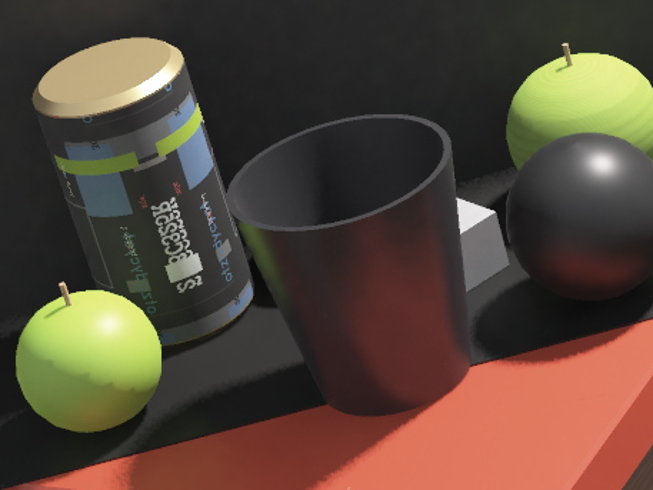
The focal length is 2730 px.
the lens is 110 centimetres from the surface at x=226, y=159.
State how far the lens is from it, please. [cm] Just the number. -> 110
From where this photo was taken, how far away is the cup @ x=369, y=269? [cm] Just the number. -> 93.8
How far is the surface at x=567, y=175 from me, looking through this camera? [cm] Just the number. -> 97.5
